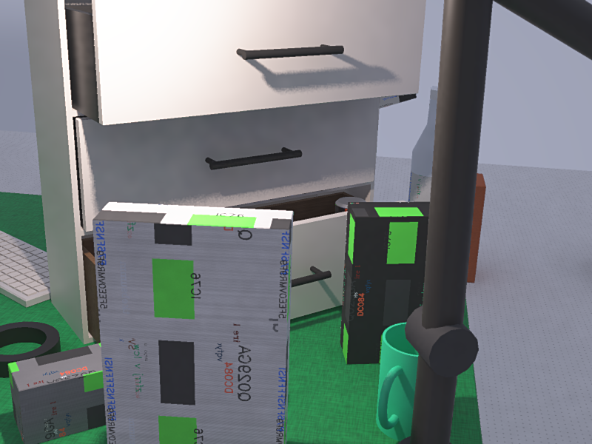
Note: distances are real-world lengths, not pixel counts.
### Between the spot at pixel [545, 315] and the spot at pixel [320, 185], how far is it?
236 centimetres

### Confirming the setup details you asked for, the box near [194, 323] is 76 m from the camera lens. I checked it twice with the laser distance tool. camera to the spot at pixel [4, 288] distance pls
119.1 centimetres

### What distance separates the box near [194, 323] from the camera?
I think there's been a mix-up: it looks like 76 centimetres, not 76 m.

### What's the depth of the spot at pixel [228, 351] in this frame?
76.9 centimetres

